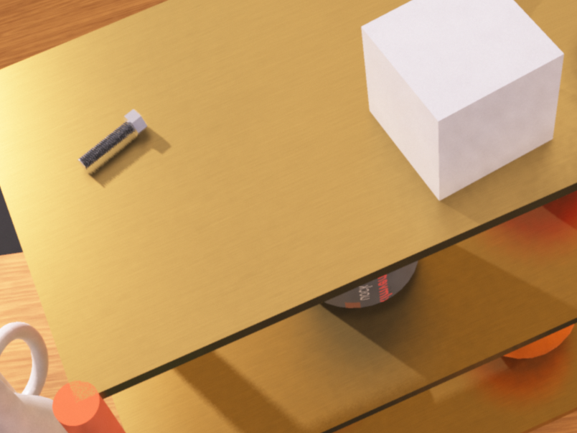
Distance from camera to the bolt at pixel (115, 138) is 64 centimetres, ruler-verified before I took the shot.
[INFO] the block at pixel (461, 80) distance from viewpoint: 55.3 centimetres
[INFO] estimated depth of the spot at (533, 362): 92.4 centimetres
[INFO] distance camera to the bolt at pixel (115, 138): 64 centimetres
